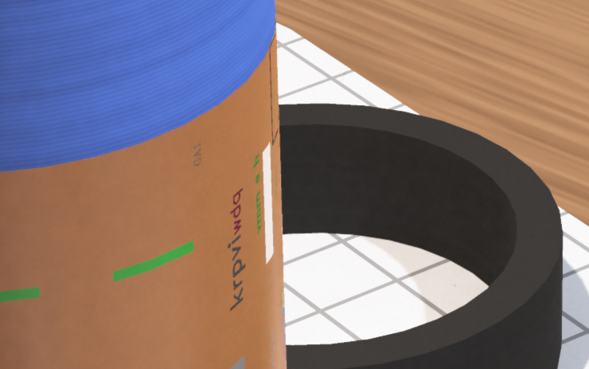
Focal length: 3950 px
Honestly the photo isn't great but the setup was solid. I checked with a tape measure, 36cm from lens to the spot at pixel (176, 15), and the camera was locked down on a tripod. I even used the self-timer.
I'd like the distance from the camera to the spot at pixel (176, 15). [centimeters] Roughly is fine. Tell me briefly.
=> Measured from the camera, the spot at pixel (176, 15) is 36cm away.
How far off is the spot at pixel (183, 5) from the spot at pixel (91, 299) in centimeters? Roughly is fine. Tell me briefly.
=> The Euclidean distance from the spot at pixel (91, 299) to the spot at pixel (183, 5) measures 3cm.
